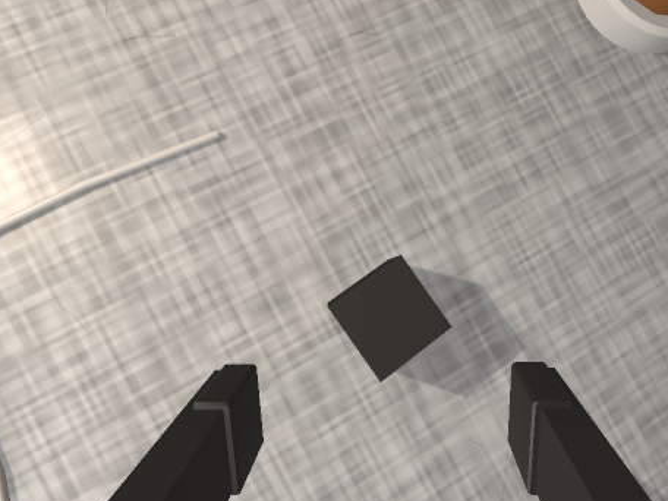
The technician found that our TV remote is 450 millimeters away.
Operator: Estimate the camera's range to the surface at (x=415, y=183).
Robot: 217 millimeters
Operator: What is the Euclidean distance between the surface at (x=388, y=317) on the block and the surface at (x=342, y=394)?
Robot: 58 millimeters
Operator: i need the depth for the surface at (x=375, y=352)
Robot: 172 millimeters
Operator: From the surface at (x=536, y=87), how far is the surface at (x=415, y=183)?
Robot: 93 millimeters
